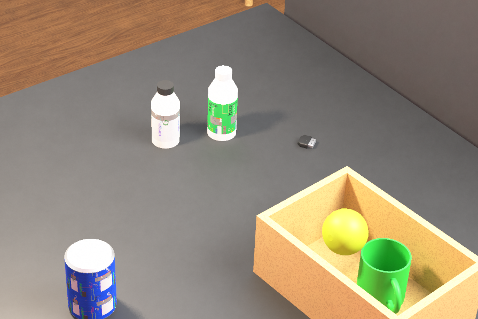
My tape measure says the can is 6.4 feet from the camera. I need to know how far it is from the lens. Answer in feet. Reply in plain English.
The range from the camera to the can is 6.4 feet.

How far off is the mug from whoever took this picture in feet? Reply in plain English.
The camera sees the mug at a depth of 6.6 feet.

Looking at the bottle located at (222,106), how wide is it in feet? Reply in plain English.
The width across the bottle located at (222,106) works out to 0.2 feet.

